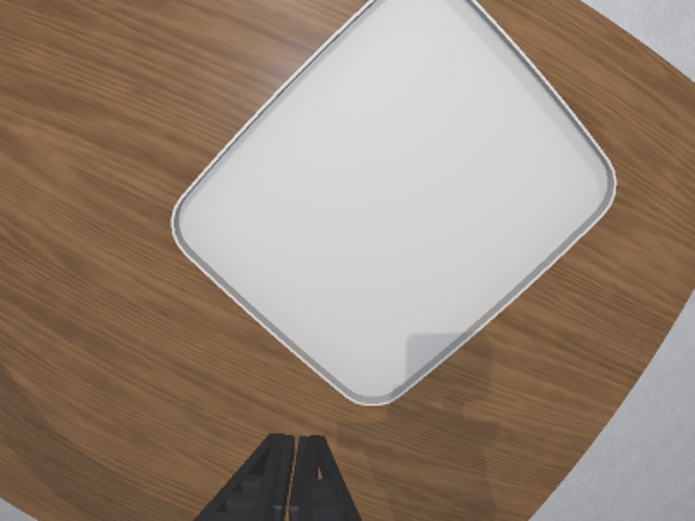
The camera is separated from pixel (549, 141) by 34.6 cm.
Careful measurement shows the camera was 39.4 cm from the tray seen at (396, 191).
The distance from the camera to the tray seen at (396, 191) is 39.4 cm.
